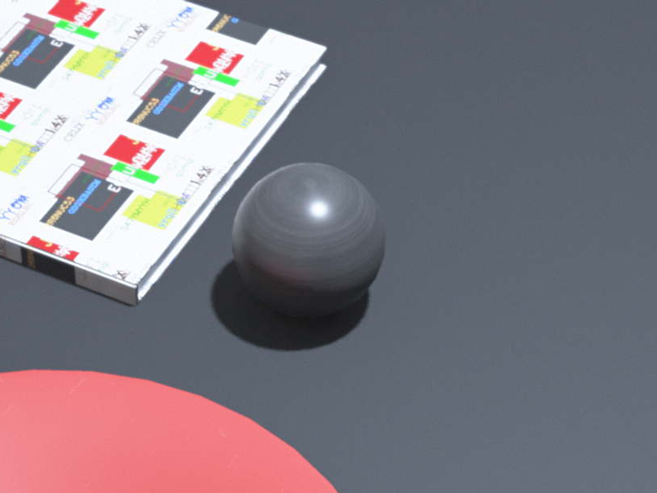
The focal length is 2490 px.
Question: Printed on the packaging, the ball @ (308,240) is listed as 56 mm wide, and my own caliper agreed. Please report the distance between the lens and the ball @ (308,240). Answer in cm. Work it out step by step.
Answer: Real size = 5.6 cm (given)
Edge pixels: (232, 240), (385, 240)
Size in pixels = 385 - 232 = 153 px
Distance from the camera = focal length * real size / size in pixels = 2490 * 5.6 / 153 = 91.1 cm
